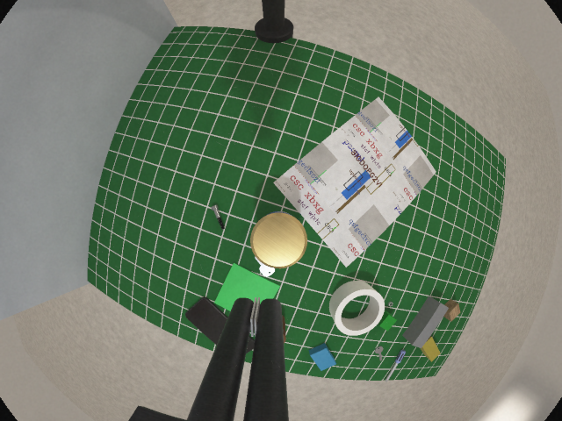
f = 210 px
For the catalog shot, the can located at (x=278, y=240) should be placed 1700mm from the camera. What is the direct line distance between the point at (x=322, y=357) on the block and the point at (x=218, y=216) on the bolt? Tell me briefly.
Somewhere around 359mm.
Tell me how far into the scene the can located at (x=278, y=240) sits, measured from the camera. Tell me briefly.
Roughly 265mm from the viewpoint.
